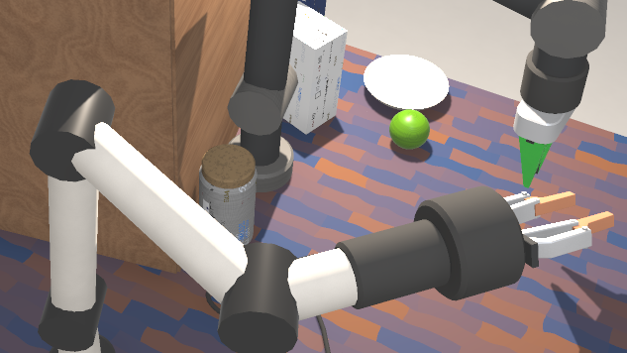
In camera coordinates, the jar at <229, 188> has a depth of 109 centimeters.
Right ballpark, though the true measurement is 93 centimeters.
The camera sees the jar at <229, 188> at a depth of 93 centimeters.
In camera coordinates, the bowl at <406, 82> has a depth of 120.9 centimeters.
